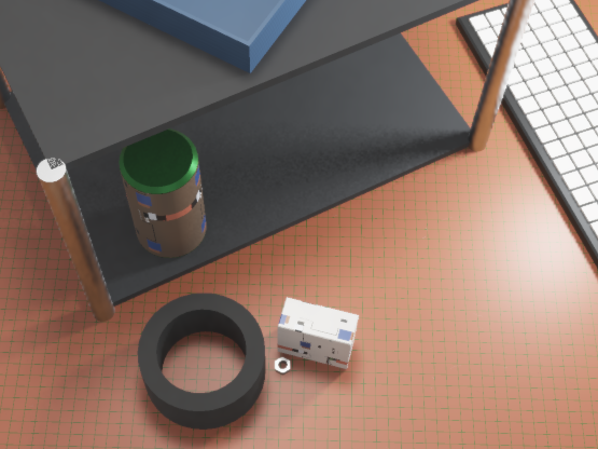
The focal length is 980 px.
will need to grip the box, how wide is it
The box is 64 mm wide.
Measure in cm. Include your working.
True size ~ 6.4 cm (as stated)
Answer: 6.4 cm
